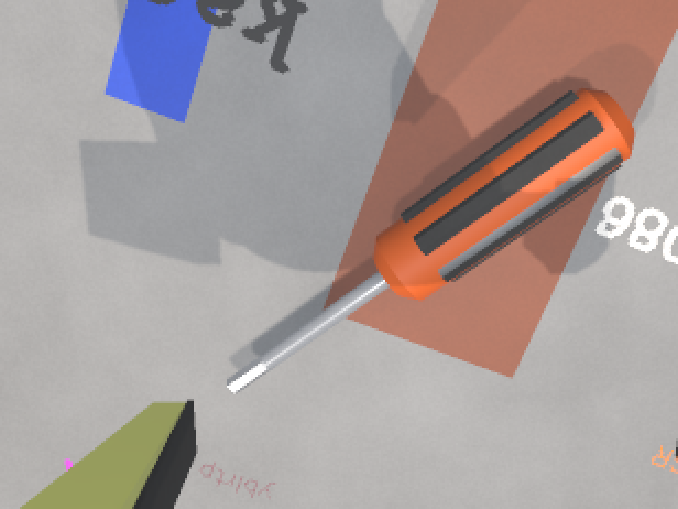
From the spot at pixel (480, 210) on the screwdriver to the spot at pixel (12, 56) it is 10.1 cm.
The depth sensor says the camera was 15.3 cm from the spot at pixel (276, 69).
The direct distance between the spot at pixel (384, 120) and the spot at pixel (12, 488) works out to 12.8 cm.
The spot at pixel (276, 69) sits 15.3 cm from the camera.
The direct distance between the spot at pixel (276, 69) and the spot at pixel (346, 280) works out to 4.7 cm.
